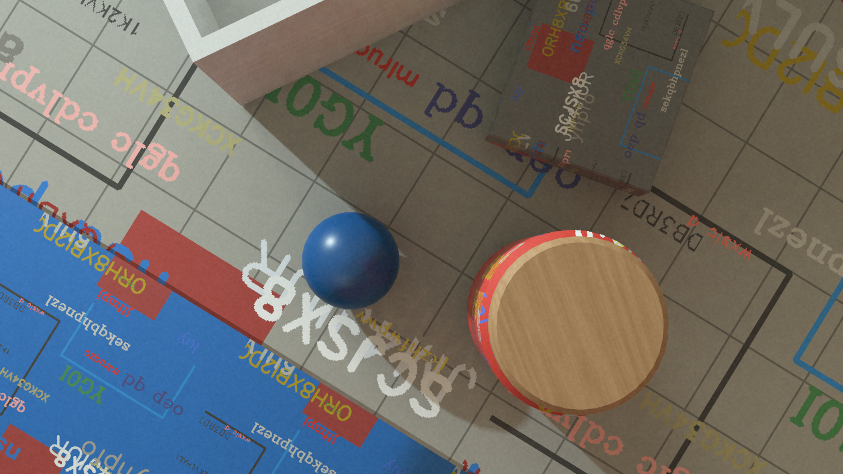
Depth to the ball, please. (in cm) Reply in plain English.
The ball has a depth from the camera of 51.4 centimetres.
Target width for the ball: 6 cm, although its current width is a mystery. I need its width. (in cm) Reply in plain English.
Width-wise, the ball comes in at 3.9 centimetres.
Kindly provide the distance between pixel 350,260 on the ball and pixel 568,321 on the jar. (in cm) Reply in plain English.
Pixel 350,260 on the ball and pixel 568,321 on the jar are 12.2 centimetres apart.
